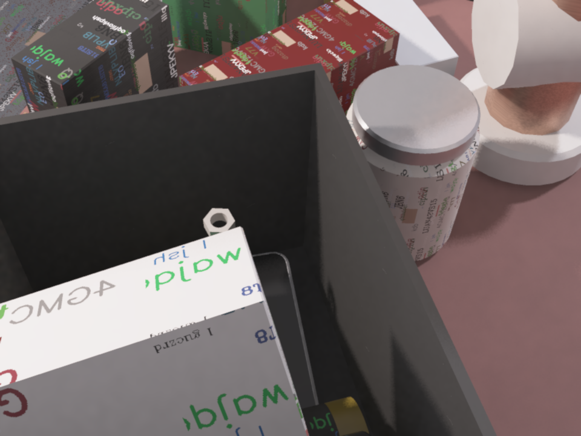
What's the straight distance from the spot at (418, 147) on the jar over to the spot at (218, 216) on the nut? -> about 0.128 metres
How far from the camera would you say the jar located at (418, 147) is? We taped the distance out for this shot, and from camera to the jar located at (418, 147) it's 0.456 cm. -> I think there's been a mix-up: it looks like 0.456 metres, not 0.456 cm.
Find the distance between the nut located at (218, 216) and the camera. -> about 0.444 metres
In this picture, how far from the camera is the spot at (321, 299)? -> about 0.524 metres
